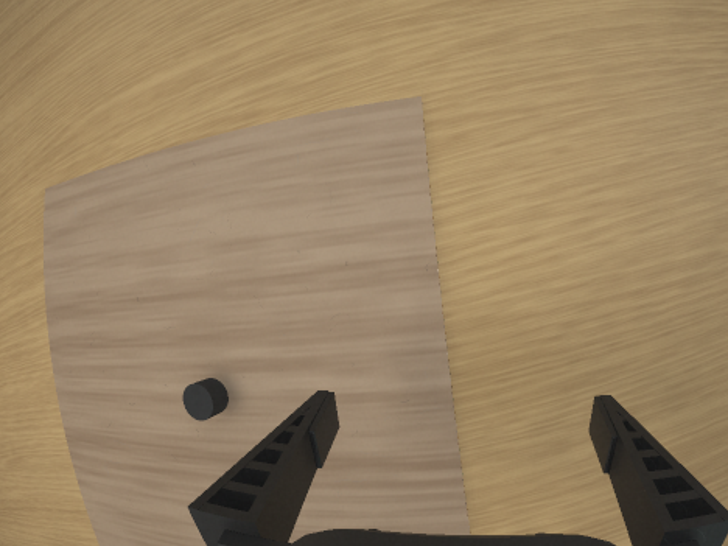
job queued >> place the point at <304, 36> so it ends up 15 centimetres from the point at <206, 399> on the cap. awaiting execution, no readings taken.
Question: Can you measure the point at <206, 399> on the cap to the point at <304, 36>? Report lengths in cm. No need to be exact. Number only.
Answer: 20

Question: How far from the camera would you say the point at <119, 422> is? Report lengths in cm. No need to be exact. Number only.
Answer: 26

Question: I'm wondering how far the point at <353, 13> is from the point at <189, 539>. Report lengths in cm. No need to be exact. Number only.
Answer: 33

